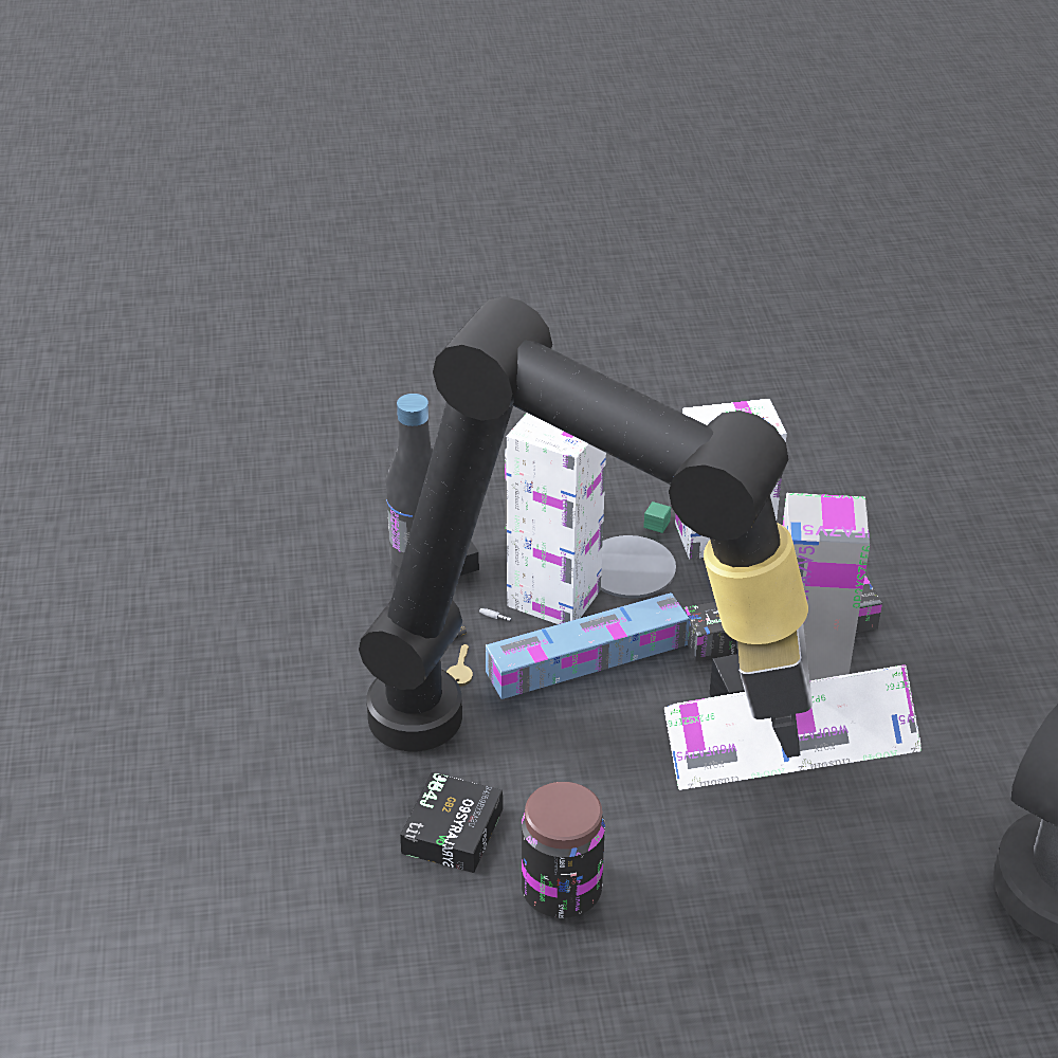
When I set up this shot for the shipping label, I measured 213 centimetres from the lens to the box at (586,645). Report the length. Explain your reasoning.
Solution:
Depth = 213.0 cm, as given
Edges: (488, 673), (687, 615)
Span in pixels = sqrt((687 - 488)^2 + (673 - 615)^2) = 207 px
Focal length: about 1850 px
Actual span = depth * span in pixels / focal length = 213.0 * 207 / 1850 = 23.8 cm
